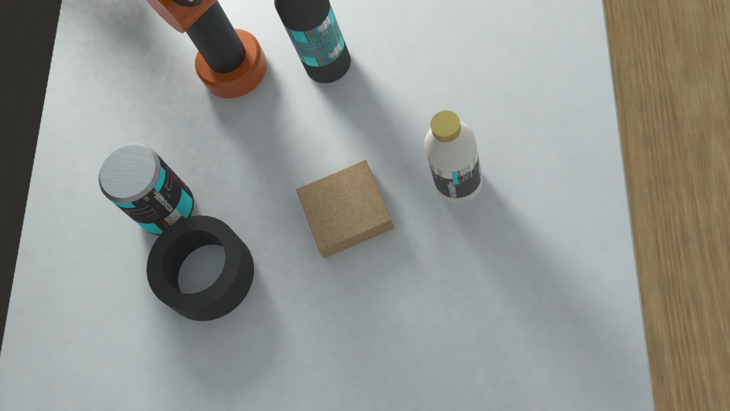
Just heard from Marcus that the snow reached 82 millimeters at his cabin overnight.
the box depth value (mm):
990
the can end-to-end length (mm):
111
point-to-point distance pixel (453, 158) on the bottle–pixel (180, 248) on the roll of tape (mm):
345
